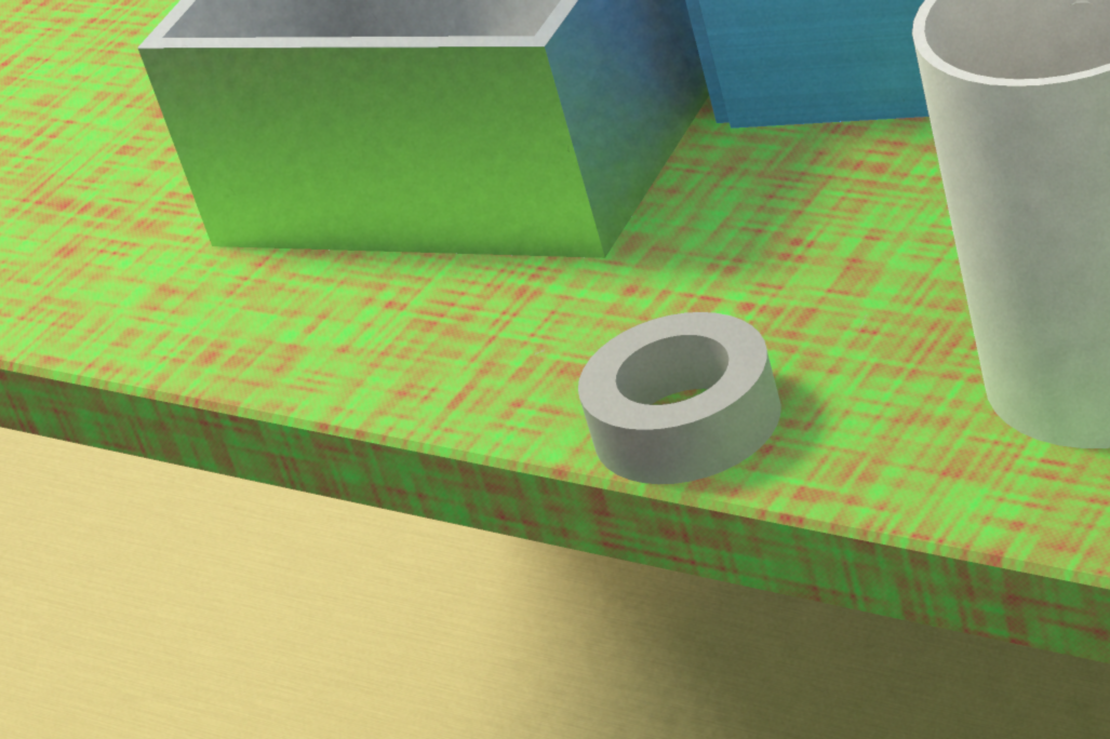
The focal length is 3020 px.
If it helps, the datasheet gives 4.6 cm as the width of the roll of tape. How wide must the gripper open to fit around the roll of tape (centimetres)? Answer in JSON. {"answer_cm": 4.6}
